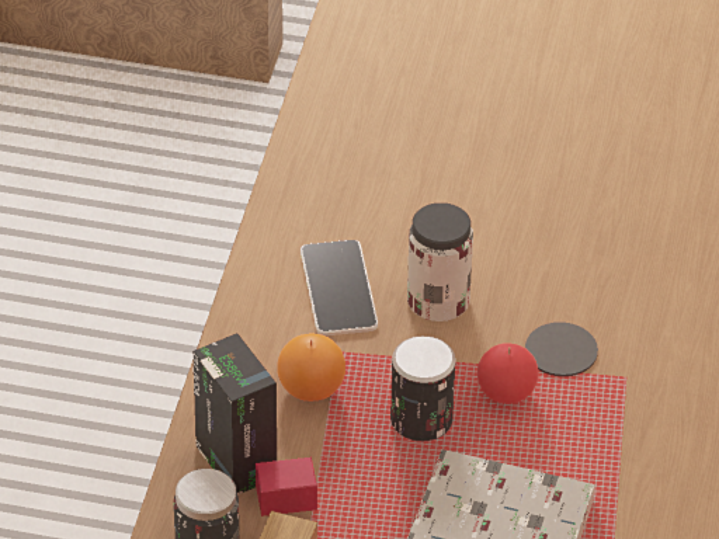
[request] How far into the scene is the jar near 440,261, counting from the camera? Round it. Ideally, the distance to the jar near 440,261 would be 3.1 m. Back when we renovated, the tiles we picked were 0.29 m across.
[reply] Approx. 4 m
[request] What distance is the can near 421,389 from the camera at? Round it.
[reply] Approx. 3.8 m
